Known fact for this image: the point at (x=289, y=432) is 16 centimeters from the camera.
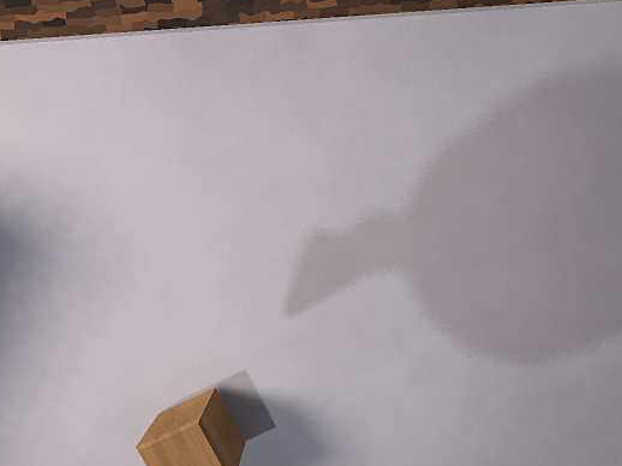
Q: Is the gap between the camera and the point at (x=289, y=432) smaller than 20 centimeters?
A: Yes.
